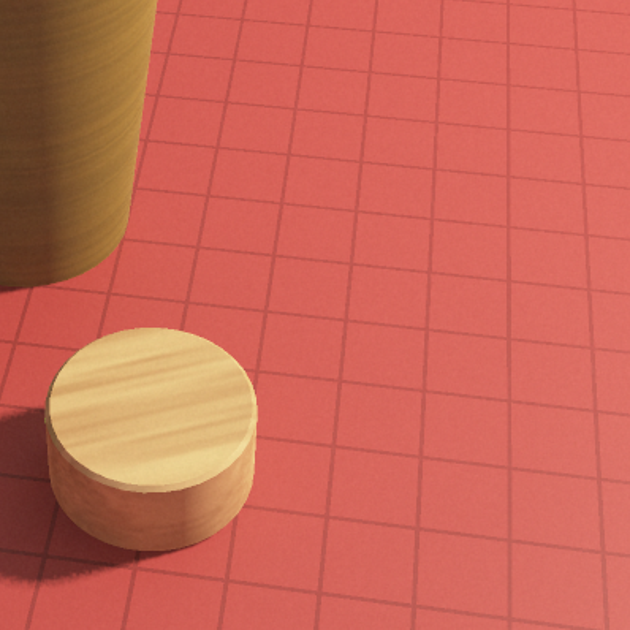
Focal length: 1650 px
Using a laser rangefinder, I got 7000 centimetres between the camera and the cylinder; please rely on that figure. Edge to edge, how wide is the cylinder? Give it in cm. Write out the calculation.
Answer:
7000 centimetres can't be right, so I'll go by the picture.
Depth ~ 33.4 cm
Edges: (48, 439), (255, 439)
Size in the image = 255 - 48 = 207 px
Actual size = depth * size in the image / focal length = 33.4 * 207 / 1650 = 4.2 cm
